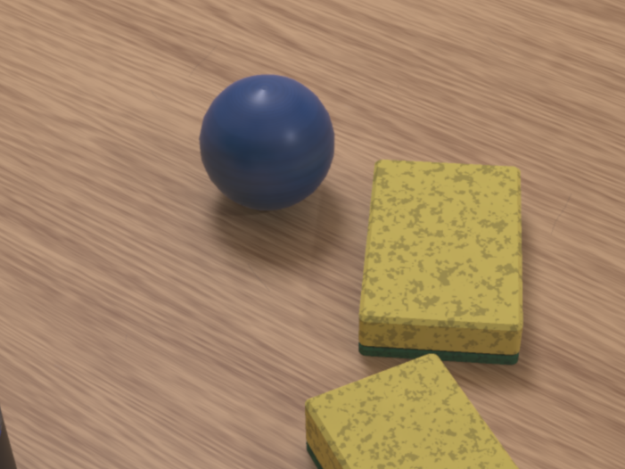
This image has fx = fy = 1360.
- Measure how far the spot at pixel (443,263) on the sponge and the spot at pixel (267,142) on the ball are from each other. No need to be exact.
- 10 cm
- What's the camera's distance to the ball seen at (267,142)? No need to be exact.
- 64 cm
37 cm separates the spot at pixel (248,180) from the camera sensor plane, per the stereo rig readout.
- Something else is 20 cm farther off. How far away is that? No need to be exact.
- 57 cm
